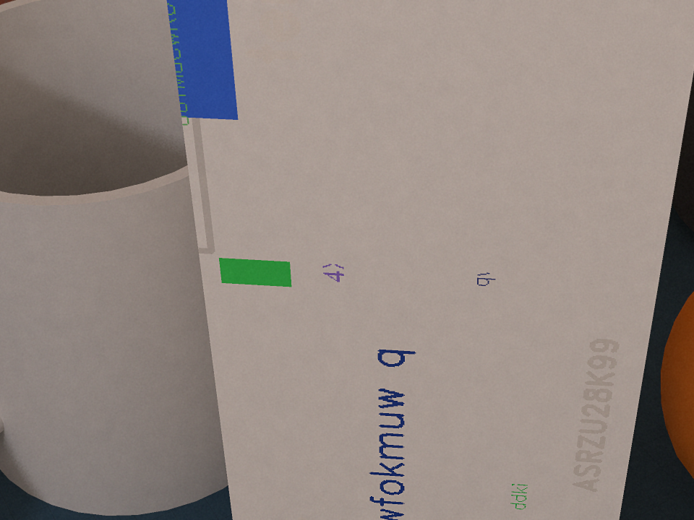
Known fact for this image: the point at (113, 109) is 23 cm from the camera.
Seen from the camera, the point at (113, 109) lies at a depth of 23 cm.
